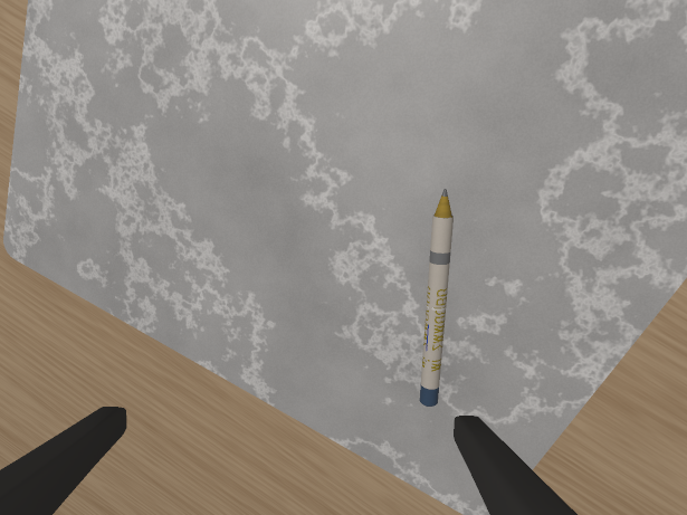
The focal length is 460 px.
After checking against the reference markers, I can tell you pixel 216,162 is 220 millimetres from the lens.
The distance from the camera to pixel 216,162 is 220 millimetres.
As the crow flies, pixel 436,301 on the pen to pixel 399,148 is 67 millimetres.
